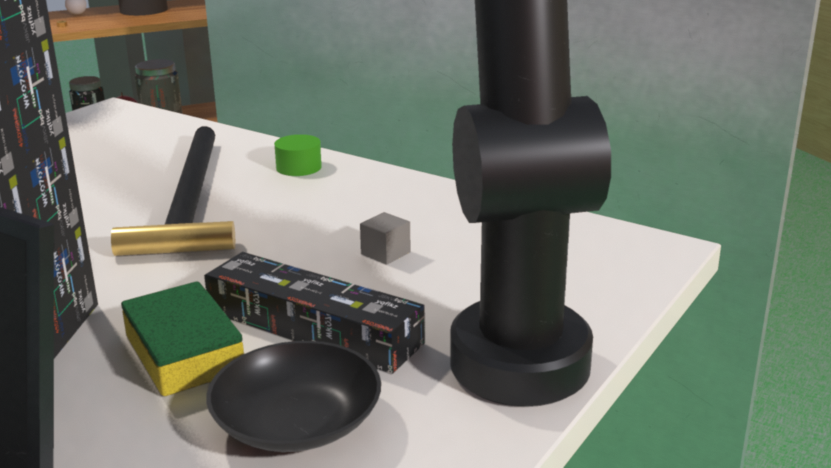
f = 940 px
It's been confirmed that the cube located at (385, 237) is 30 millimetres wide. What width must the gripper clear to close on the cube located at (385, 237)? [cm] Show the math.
Physical size = 3.0 cm (your figure)
So the width is 3.0 cm.
